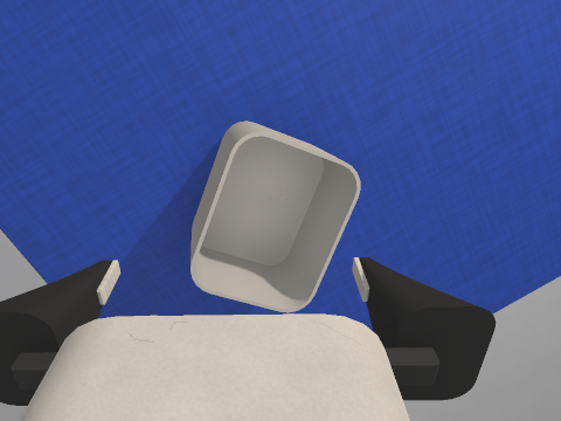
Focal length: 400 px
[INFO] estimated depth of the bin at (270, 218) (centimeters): 36
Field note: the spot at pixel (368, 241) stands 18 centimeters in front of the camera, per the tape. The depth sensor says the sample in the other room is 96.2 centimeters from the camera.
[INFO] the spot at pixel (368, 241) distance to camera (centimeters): 18
